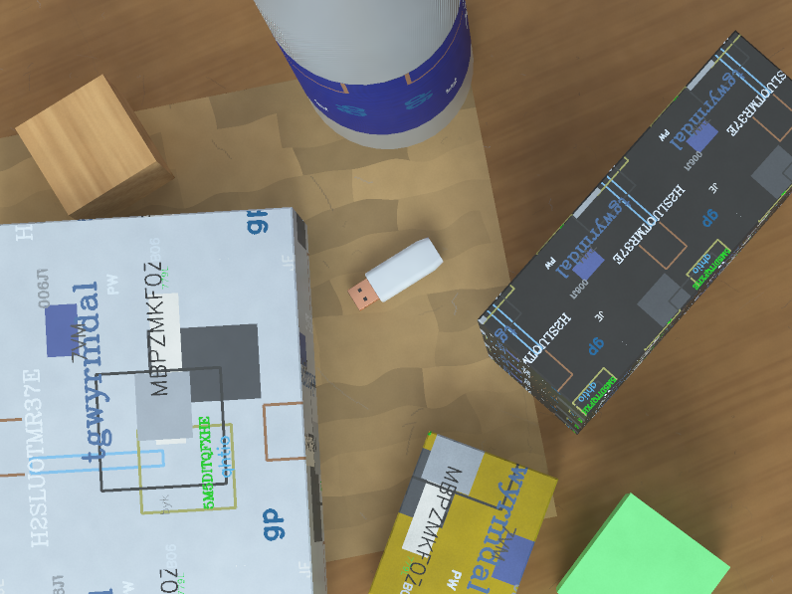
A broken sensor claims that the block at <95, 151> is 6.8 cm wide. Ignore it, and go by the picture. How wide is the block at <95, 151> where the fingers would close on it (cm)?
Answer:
5.3
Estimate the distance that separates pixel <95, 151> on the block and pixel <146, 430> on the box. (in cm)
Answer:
14
